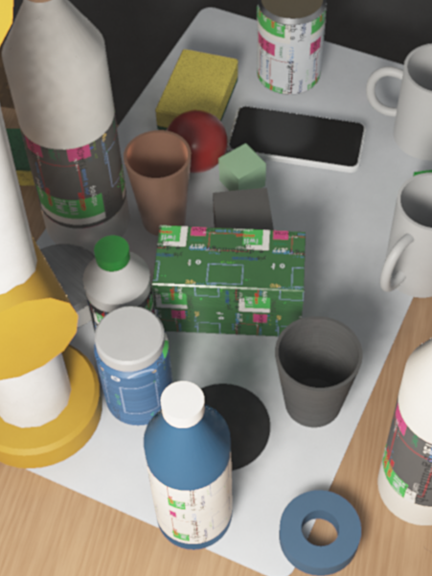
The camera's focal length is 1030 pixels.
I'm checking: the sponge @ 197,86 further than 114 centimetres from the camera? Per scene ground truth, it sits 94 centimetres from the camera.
No
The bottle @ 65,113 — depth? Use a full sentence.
The bottle @ 65,113 has a depth from the camera of 73.4 centimetres.
